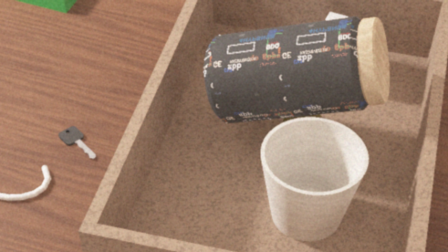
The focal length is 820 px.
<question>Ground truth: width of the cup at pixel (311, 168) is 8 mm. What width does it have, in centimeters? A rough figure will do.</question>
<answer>8 mm can't be right. It looks like about 8 cm.</answer>
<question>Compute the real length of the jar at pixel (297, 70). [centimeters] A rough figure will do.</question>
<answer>approx. 16 cm</answer>
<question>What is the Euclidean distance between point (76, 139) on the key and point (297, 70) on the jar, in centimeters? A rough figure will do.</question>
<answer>approx. 23 cm</answer>
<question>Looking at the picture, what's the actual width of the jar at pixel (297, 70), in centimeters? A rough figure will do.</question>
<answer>approx. 8 cm</answer>
